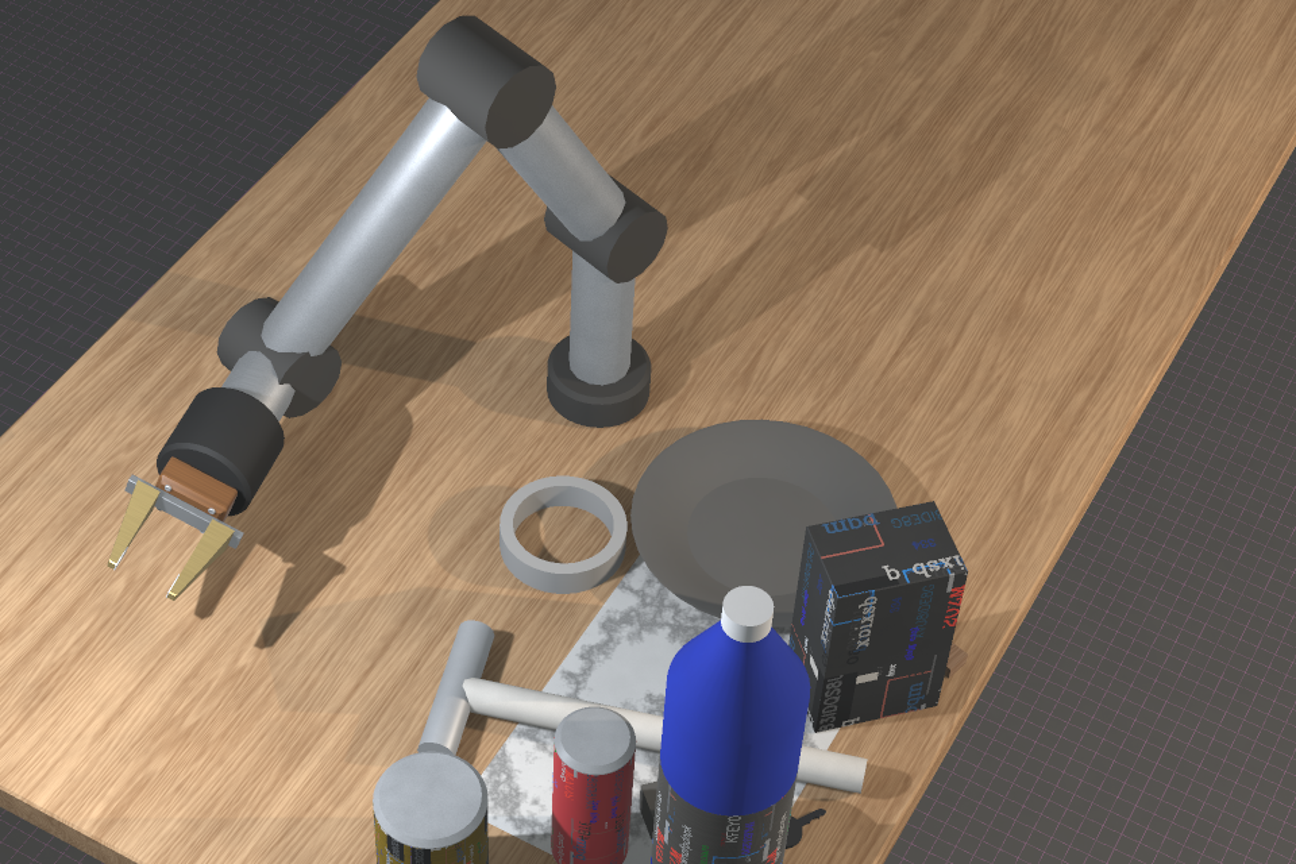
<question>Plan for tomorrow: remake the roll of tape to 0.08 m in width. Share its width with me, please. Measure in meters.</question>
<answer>About 0.09 m</answer>
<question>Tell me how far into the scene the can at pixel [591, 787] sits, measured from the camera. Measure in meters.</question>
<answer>About 1.58 m</answer>
